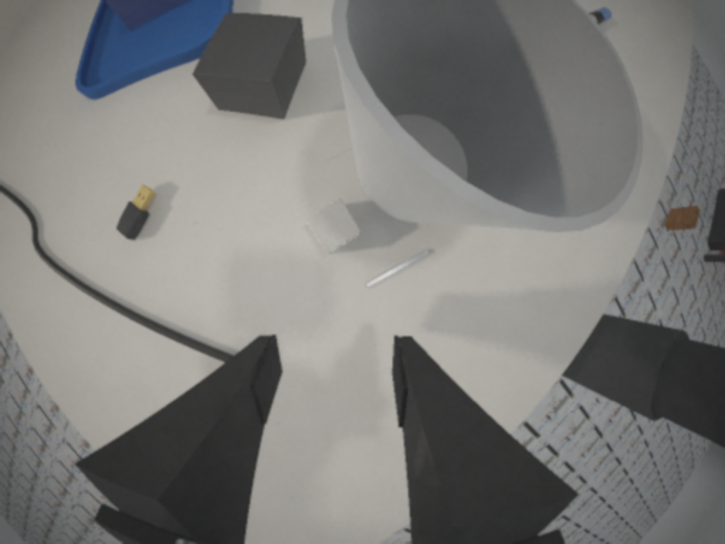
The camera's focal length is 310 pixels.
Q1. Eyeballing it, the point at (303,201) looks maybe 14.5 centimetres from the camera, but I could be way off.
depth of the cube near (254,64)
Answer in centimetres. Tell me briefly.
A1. About 10.7 centimetres.

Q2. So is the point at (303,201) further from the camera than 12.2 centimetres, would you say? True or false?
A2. true

